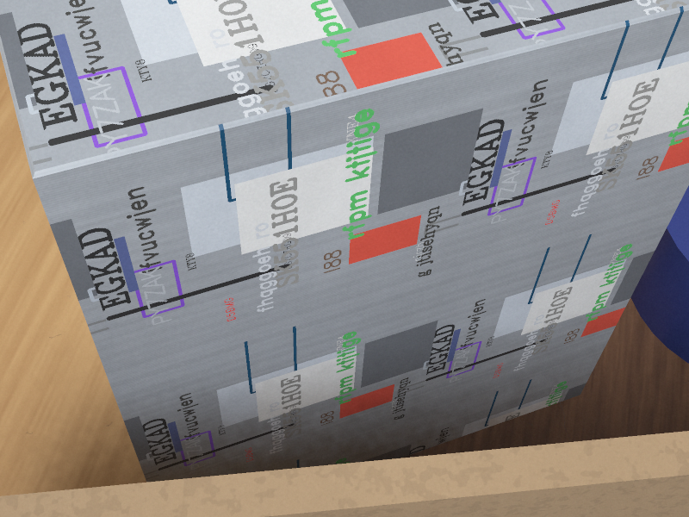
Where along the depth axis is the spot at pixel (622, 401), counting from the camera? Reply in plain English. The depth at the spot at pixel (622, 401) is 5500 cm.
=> 5500 cm can't be right. It looks like about 36.5 cm.
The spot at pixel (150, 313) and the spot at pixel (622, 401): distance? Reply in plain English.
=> About 21.6 cm.
